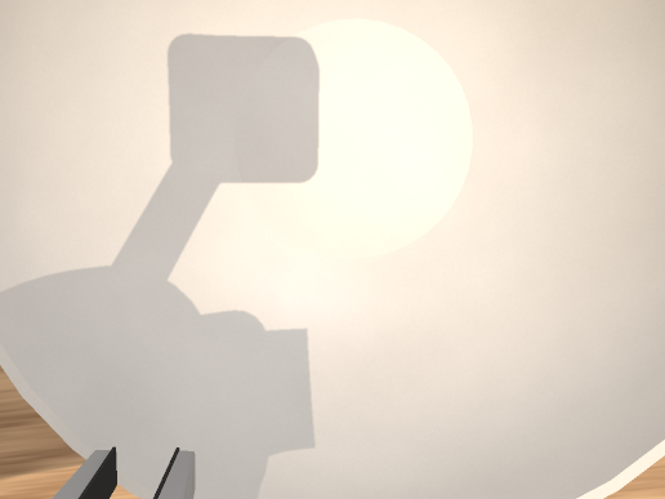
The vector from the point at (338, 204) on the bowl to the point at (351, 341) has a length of 5 cm.
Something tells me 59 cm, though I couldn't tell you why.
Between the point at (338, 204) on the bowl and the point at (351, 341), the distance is 5 cm.
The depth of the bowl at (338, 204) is 22 cm.
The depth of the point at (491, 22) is 20 cm.
